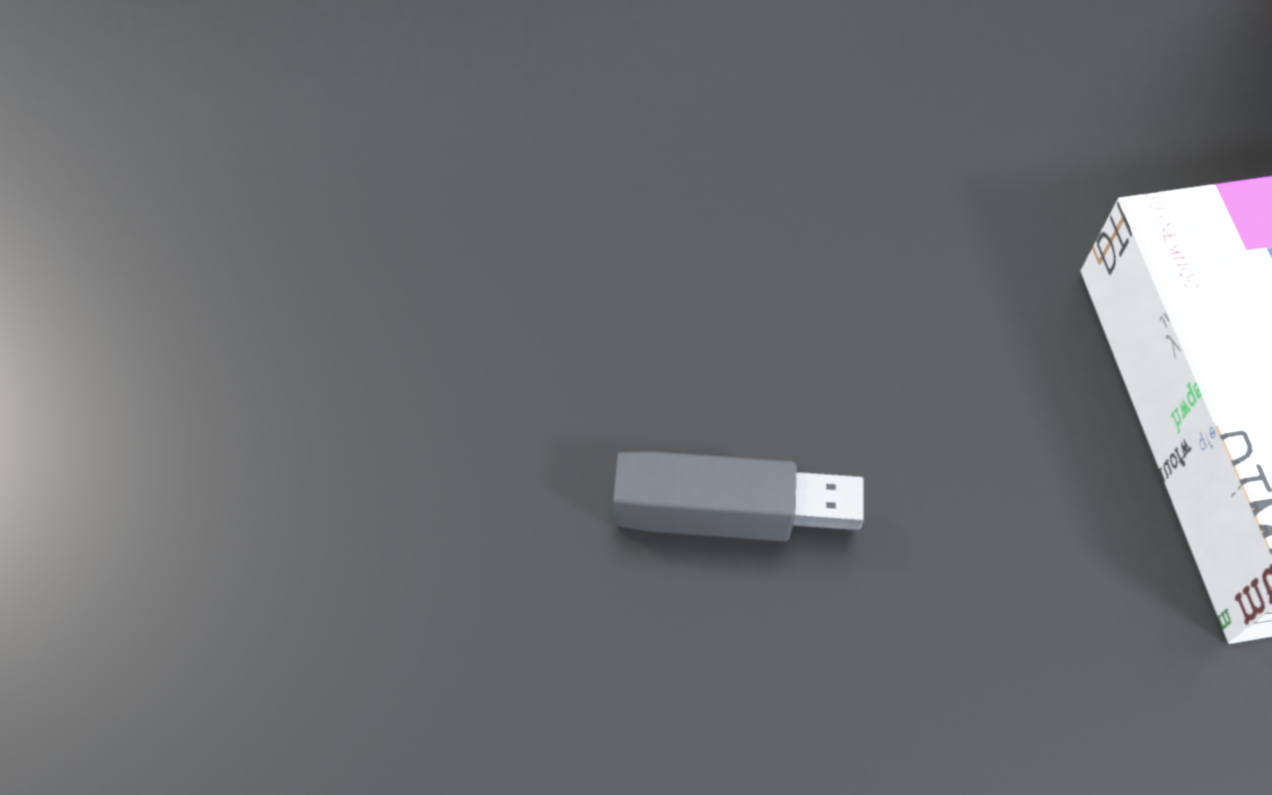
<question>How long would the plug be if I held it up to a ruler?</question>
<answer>The span of the plug along its longest direction is 4.3 cm.</answer>
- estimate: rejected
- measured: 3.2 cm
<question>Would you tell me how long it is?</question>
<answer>The span of the plug along its longest direction is 3.2 cm.</answer>
